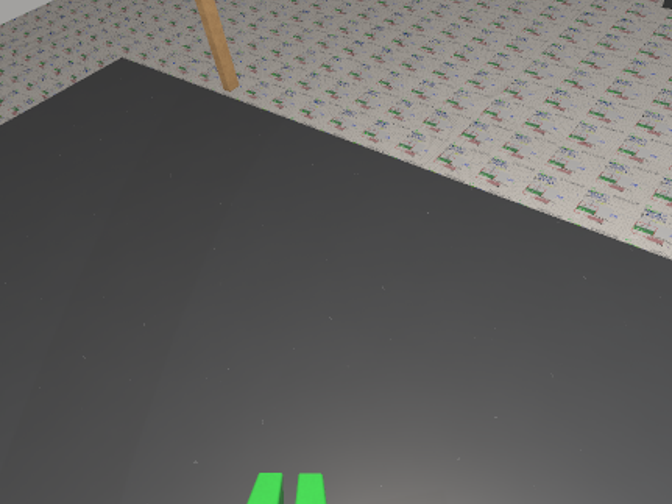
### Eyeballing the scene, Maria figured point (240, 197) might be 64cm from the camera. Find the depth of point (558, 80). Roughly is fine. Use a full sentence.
Point (558, 80) has a depth from the camera of 240cm.

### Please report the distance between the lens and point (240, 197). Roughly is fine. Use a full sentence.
The camera sees point (240, 197) at a depth of 71cm.

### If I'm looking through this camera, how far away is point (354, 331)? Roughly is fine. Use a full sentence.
Seen from the camera, point (354, 331) lies at a depth of 53cm.

